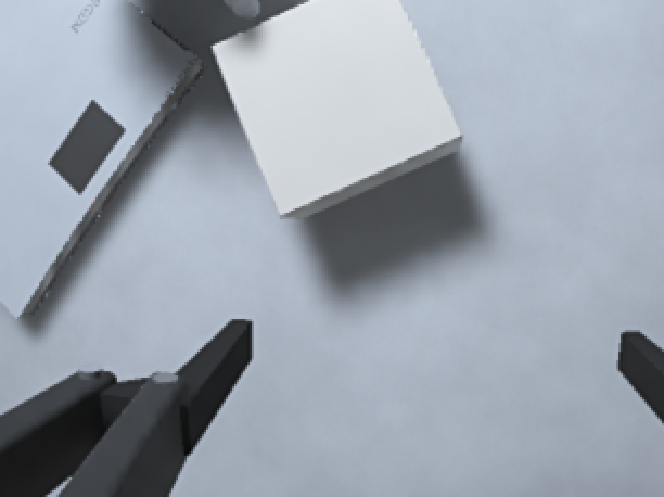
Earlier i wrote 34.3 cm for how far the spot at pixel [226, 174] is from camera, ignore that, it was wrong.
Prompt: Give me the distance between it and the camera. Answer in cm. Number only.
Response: 30.3

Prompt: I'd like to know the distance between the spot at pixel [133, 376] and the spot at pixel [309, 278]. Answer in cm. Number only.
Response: 10.2

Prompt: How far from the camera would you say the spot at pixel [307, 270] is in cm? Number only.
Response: 29.9

